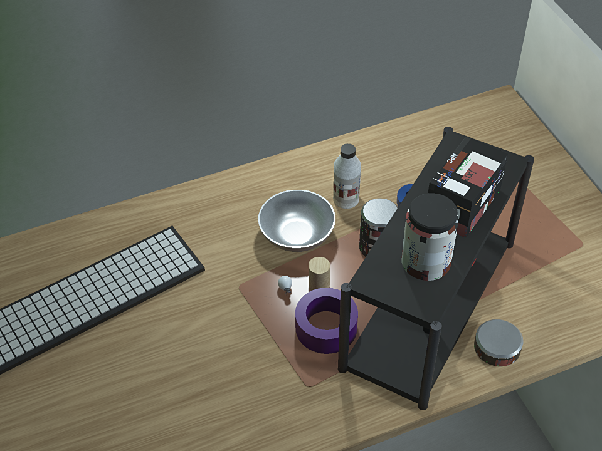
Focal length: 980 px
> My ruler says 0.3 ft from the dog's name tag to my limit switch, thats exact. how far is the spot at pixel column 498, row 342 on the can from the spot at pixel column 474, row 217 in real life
Around 0.9 ft.
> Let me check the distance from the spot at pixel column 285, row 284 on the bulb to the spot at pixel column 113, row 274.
Around 1.1 ft.
